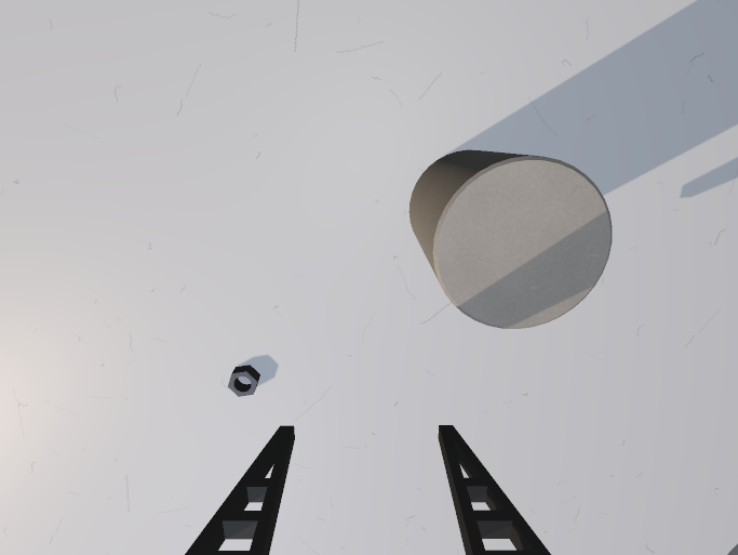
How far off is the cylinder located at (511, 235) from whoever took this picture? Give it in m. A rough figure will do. About 0.12m.
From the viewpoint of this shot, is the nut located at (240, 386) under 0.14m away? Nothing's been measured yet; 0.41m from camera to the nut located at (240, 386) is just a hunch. nope
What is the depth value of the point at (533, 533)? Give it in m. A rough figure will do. It's about 0.09m away.
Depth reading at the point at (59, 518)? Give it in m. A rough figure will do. Its depth is about 0.24m.
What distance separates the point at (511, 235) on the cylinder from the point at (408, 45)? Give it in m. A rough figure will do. My estimate is 0.1m.
